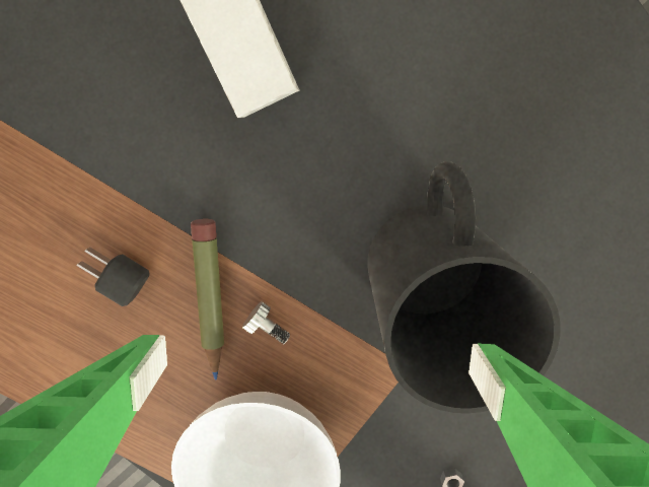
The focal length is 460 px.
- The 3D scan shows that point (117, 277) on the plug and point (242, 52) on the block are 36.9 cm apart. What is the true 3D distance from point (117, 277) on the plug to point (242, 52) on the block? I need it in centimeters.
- 36.9 cm.
